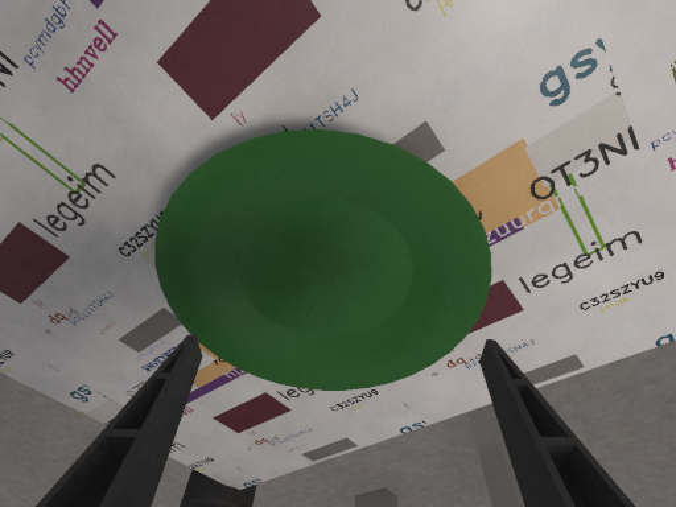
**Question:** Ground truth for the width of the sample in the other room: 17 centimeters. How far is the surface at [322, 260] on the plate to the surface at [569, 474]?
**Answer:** roughly 17 centimeters

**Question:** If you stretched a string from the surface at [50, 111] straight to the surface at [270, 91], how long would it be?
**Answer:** roughly 12 centimeters

